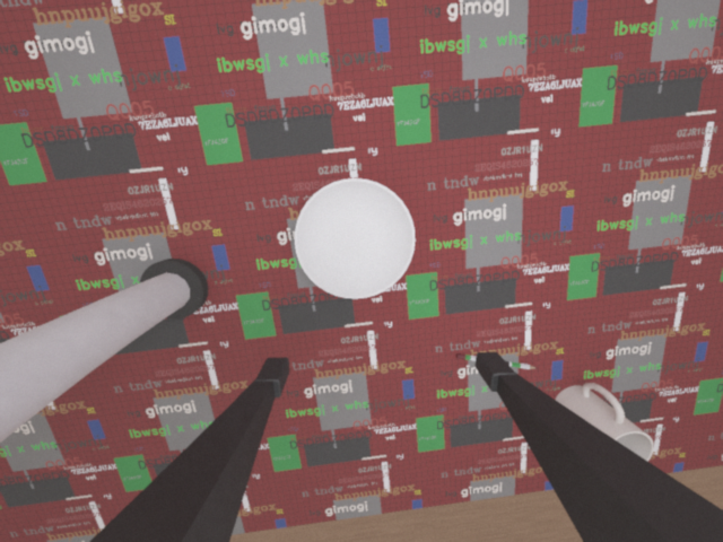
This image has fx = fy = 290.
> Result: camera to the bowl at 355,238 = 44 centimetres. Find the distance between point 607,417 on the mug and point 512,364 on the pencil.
14.9 centimetres
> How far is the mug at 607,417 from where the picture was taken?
45.5 centimetres
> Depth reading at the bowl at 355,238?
44 centimetres
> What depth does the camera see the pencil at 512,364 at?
50.2 centimetres
